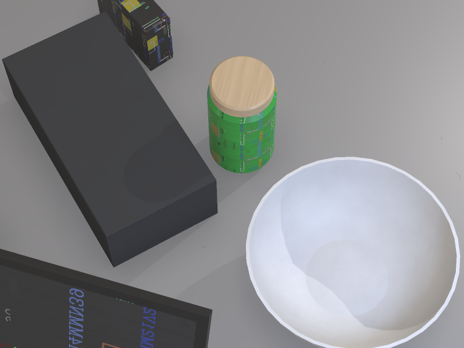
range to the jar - 0.997 meters.
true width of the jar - 0.061 meters.
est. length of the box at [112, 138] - 0.228 meters.
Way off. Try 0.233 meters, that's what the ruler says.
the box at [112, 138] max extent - 0.233 meters.
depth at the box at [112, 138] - 1.059 meters.
